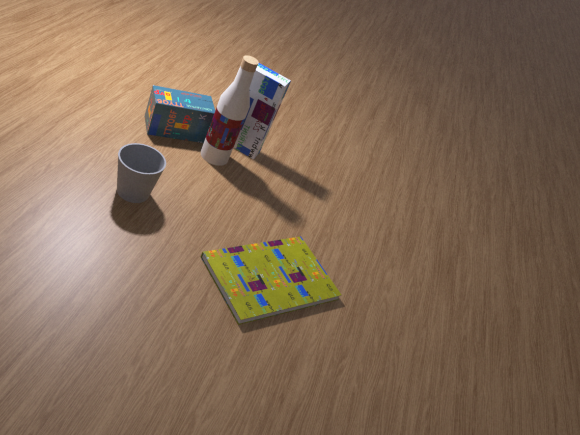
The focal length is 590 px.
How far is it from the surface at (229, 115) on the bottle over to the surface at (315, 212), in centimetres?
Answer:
26.5
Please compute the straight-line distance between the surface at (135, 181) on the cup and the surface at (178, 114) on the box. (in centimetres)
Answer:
23.9
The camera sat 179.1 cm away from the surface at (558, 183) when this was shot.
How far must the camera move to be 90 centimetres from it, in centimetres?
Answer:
89.1
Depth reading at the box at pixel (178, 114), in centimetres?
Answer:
117.4
